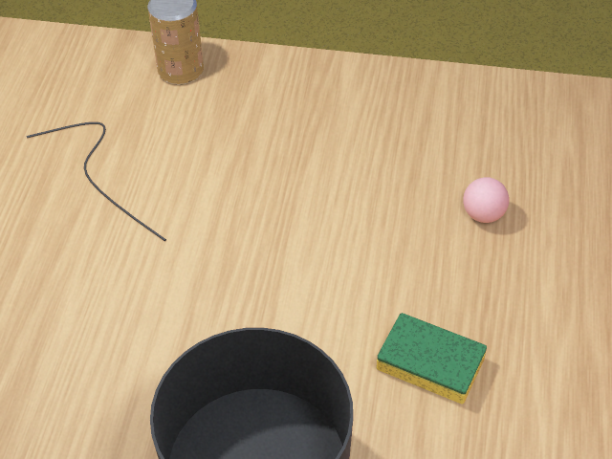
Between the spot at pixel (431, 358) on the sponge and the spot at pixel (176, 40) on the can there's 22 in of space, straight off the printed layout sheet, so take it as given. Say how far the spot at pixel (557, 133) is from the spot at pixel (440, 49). About 43 in.
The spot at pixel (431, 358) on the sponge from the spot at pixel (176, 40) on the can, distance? 22 in.
